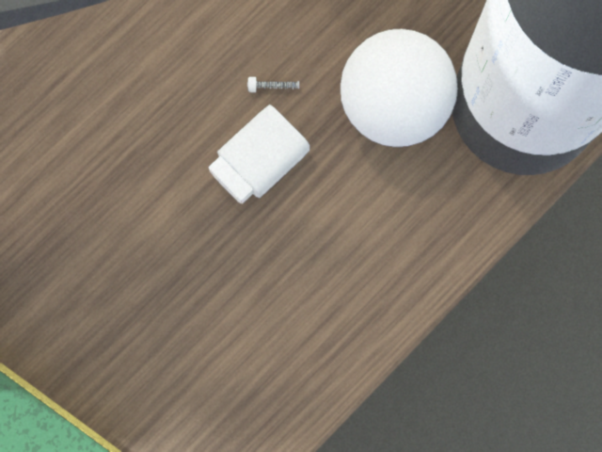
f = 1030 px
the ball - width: 5.5 cm
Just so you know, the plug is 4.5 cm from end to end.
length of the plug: 4.5 cm
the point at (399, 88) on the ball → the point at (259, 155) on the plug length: 8 cm
